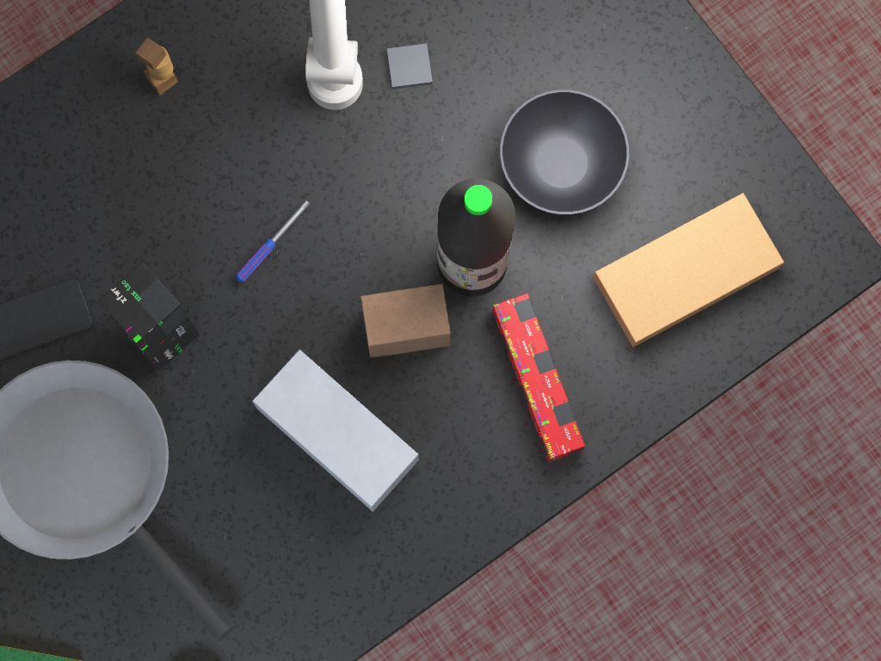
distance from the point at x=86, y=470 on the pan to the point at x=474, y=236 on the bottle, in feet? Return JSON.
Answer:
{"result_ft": 1.9}
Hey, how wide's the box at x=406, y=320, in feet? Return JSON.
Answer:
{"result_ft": 0.3}
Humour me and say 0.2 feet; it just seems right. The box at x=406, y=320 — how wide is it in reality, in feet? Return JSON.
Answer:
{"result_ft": 0.3}
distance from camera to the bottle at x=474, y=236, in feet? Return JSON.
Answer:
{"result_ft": 7}
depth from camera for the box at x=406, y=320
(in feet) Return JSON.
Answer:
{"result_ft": 7.5}
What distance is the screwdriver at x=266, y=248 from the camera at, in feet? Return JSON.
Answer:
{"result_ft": 7.8}
